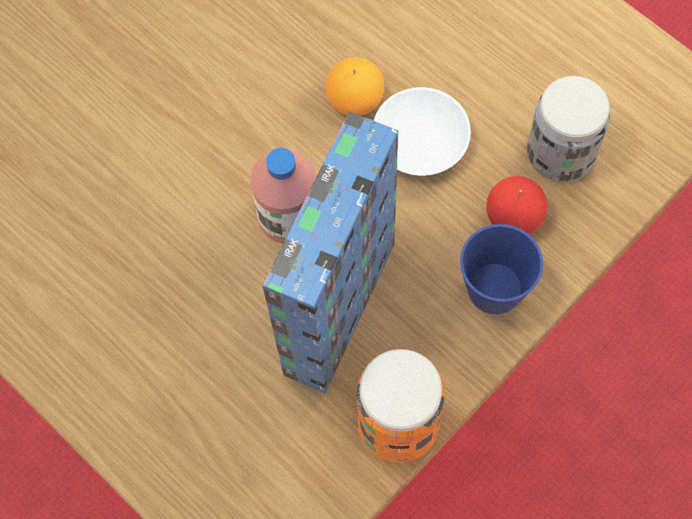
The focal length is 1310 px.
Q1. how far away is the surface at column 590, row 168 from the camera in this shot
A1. around 4.8 ft

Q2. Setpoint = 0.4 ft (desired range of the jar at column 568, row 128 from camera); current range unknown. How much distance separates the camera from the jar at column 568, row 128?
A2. around 4.5 ft

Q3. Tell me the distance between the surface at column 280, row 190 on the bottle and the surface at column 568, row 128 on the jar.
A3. around 1 ft

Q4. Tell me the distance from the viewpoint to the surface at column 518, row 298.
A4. around 4.4 ft

